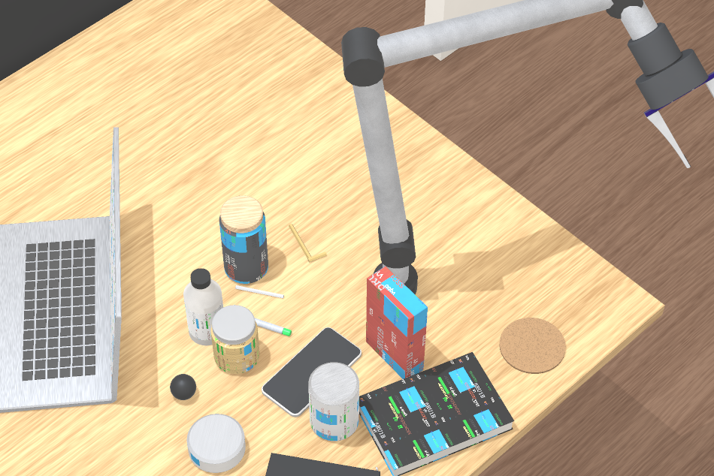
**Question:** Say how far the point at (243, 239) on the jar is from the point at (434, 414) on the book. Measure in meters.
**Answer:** 0.4 metres

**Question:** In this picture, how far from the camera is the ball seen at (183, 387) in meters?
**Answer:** 2.37 metres

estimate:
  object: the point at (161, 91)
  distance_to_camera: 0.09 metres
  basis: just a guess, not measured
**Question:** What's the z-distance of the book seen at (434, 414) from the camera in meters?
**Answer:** 2.36 metres

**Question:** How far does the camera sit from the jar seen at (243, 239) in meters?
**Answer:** 2.44 metres

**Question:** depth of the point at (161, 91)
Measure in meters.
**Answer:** 2.79 metres

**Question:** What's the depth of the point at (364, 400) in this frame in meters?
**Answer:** 2.37 metres

